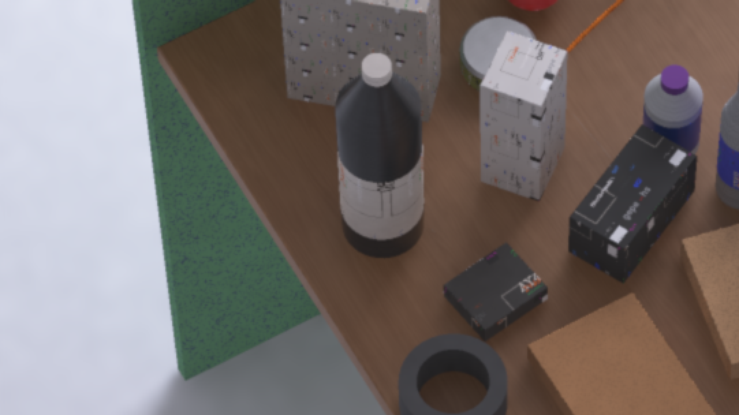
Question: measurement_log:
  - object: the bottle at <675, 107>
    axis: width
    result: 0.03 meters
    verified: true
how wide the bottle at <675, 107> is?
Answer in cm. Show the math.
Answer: Physical size = 3.0 cm (given)
Answer: 3.0 cm
